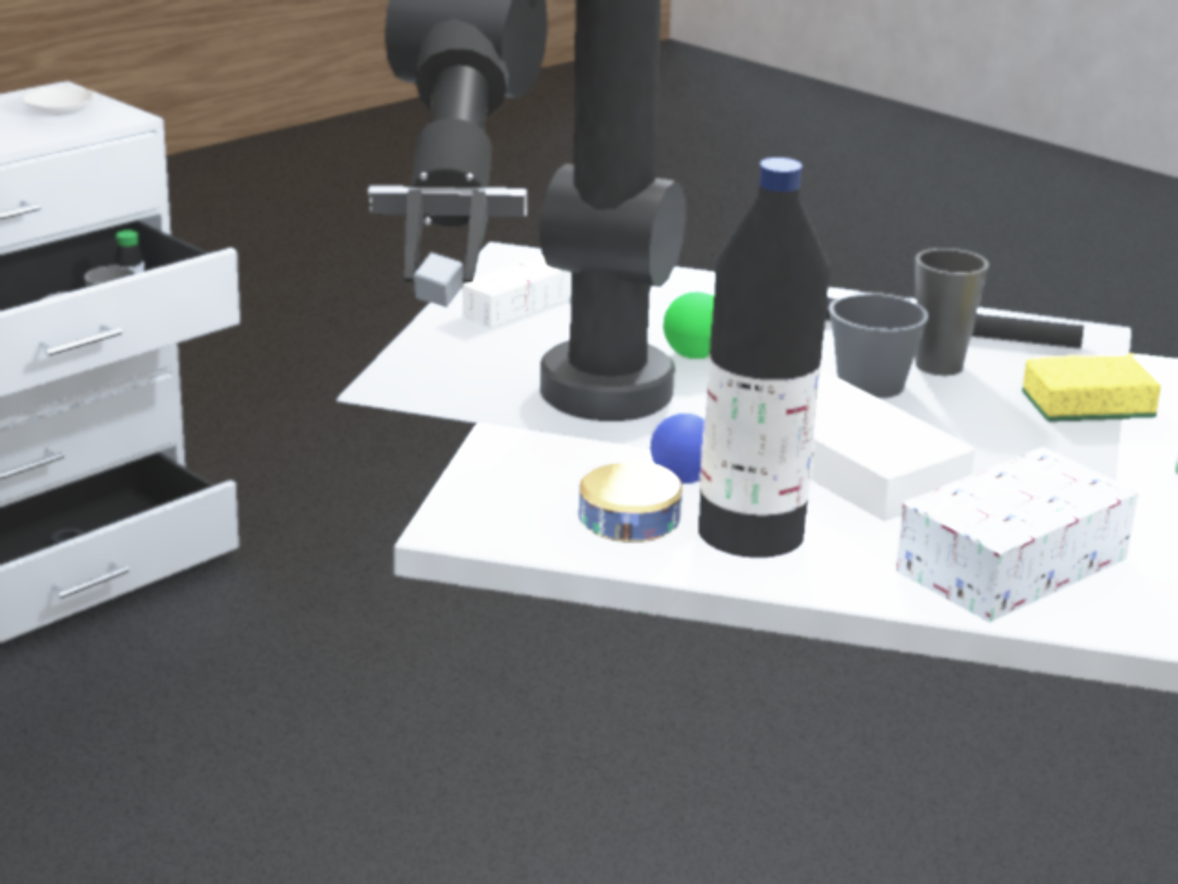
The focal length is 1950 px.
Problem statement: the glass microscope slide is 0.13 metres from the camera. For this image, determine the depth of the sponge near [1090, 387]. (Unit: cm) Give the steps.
True span: about 12.6 cm
Edges: (1022, 388), (1162, 388)
Span in pixels = 1162 - 1022 = 140 px
Distance = focal length * true span / span in pixels = 1950 * 12.6 / 140 = 175.5 cm
